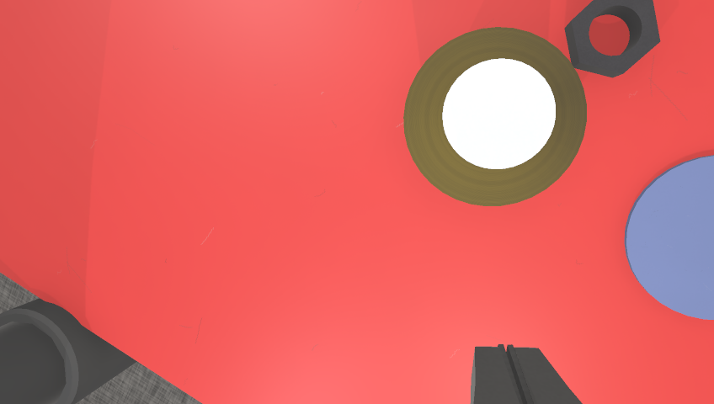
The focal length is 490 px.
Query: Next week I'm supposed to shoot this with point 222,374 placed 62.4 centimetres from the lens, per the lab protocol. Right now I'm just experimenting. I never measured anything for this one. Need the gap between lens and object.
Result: about 35.8 centimetres
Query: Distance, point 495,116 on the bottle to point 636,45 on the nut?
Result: about 16.5 centimetres
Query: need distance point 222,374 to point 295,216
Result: about 13.3 centimetres
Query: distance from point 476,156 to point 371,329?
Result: about 21.4 centimetres
